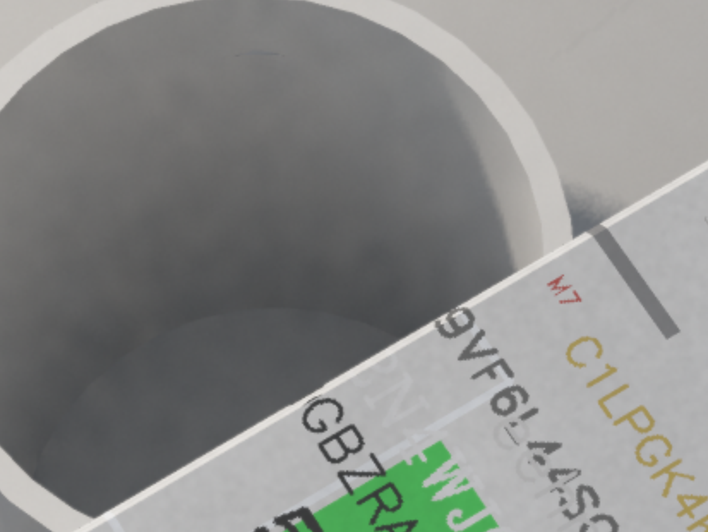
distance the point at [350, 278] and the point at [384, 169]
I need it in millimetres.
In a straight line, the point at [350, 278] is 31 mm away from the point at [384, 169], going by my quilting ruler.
31 mm.
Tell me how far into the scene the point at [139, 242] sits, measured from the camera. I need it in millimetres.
371 mm.
